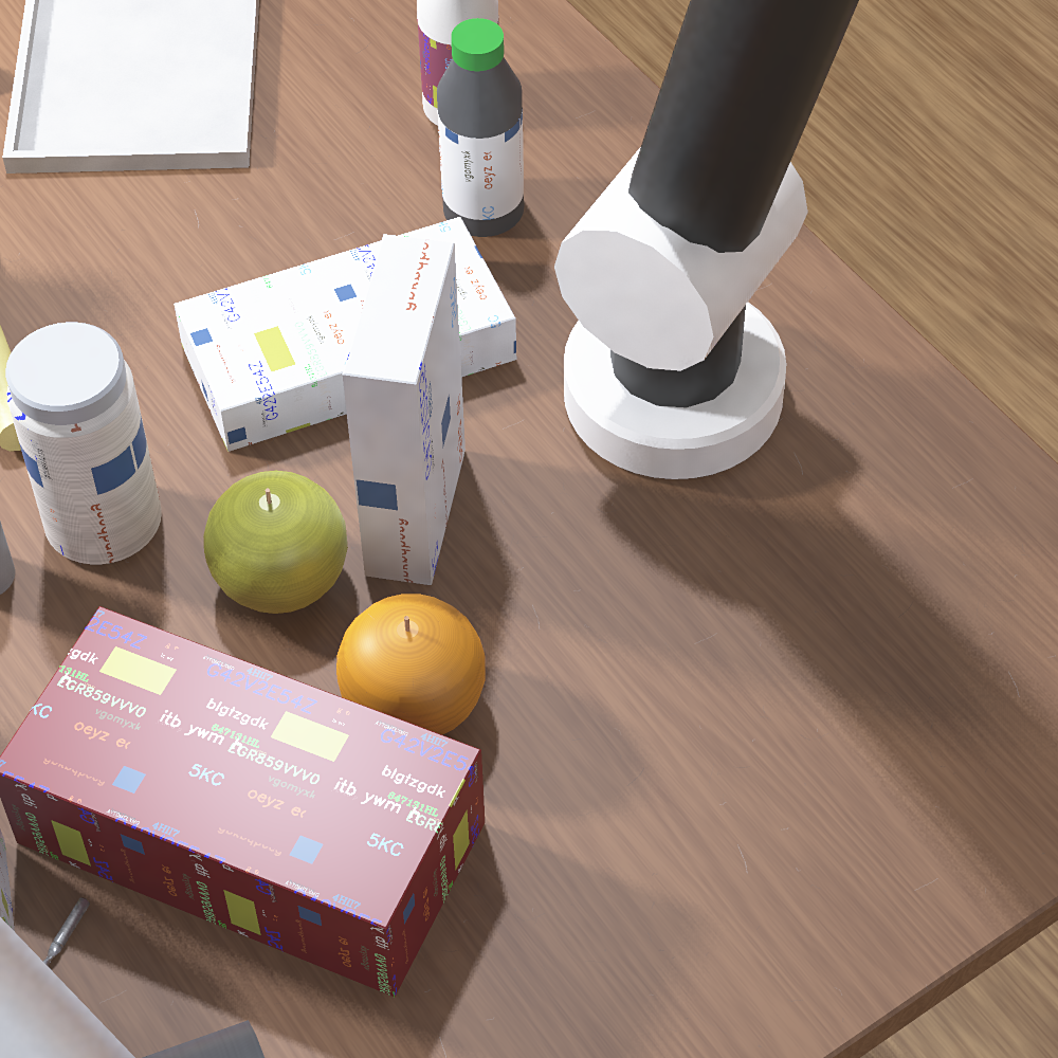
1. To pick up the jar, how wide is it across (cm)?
6.4 cm
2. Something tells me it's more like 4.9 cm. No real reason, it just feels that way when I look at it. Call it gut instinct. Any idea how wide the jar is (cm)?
6.4 cm
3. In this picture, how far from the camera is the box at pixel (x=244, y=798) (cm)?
116.8 cm
